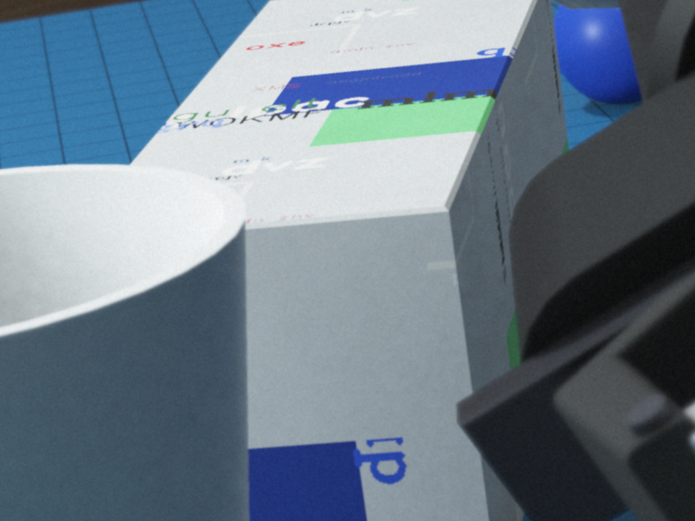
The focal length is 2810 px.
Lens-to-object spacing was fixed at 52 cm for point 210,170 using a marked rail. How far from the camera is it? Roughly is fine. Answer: 52 cm.
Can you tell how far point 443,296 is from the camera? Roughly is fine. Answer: 48 cm.
